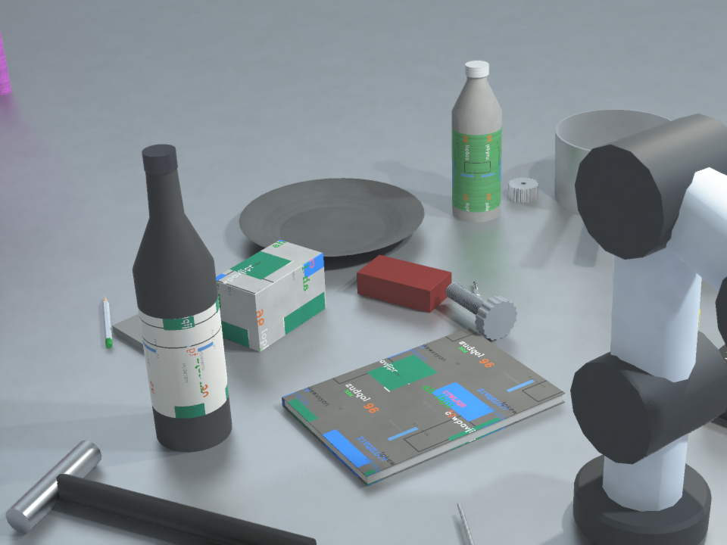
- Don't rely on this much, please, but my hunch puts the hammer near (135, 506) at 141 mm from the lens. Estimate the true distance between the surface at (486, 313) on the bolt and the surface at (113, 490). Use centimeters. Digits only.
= 45.2
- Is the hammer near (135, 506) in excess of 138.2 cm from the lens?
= No.
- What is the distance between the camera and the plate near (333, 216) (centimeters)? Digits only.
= 163.7
